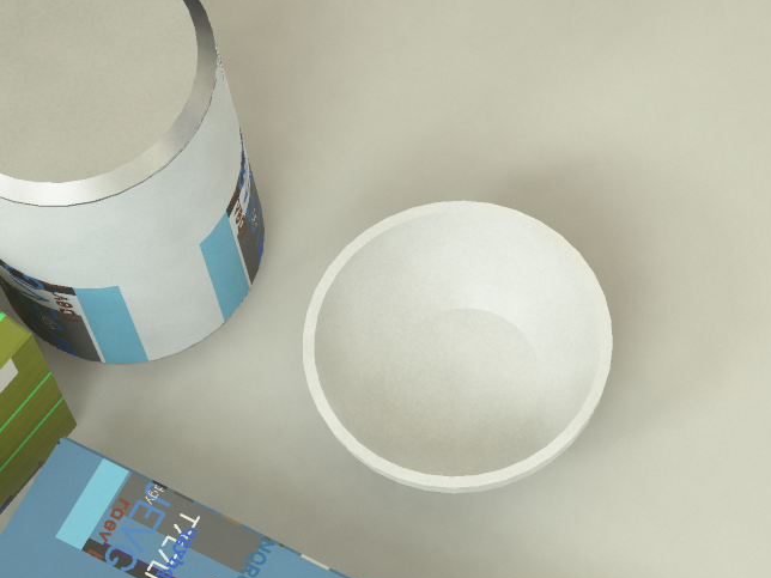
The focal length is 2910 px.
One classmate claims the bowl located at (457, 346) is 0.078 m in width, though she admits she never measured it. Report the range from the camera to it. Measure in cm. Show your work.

Physical size ≈ 8.0 cm
Edges: (303, 347), (611, 347)
Apparent size = 611 - 303 = 308 px
Distance from the camera = focal length × physical size / apparent size = 2910 × 8.0 / 308 = 75.6 cm
